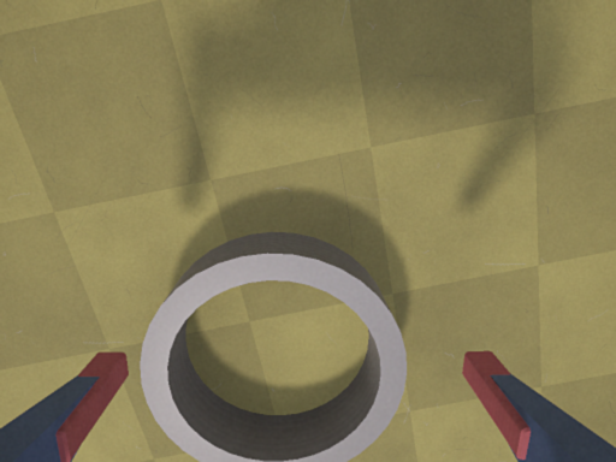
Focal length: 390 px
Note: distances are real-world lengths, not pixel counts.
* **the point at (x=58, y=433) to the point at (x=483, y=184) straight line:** 5.7 inches
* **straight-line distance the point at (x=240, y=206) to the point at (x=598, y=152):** 5.3 inches
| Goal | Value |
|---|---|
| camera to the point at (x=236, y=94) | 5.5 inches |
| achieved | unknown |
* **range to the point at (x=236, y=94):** 5.2 inches
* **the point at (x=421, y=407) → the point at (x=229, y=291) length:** 4 inches
